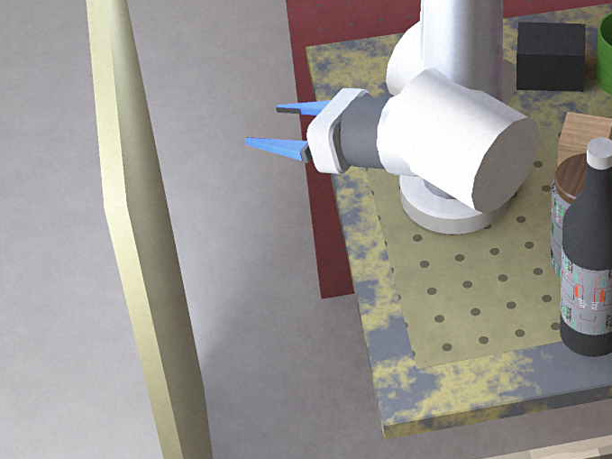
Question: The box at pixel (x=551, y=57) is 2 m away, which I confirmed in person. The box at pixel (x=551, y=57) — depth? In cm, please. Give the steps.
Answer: Distance from the camera = 200.0 cm (given)
There's nothing to calculate: the depth is 200.0 cm.
